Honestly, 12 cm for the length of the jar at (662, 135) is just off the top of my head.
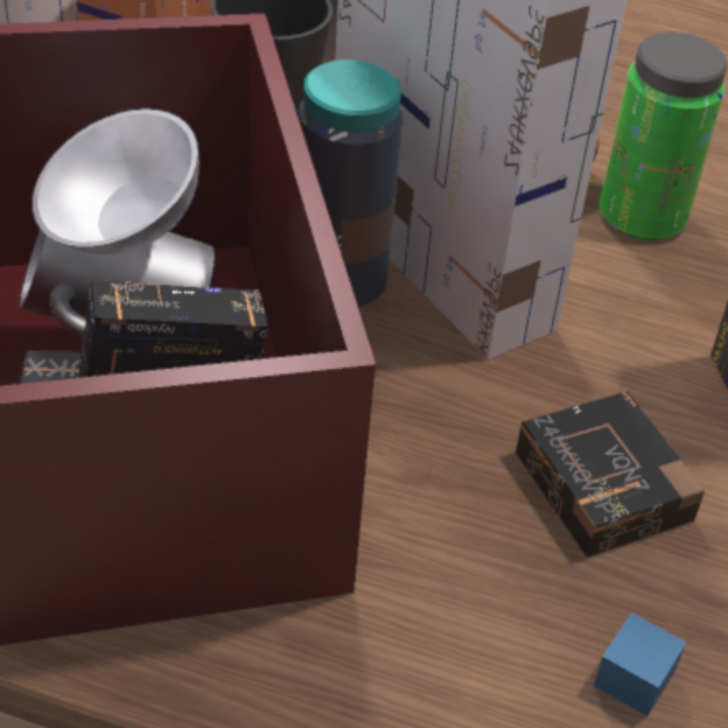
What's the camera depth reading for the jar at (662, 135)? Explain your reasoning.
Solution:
Real size: about 14.1 cm
Endpoints: (633, 235), (689, 34)
Size in pixels = sqrt((689 - 633)^2 + (235 - 34)^2) = 209 px
Focal length: about 1430 px
Depth = focal length * real size / size in pixels = 1430 * 14.1 / 209 = 96.5 cm
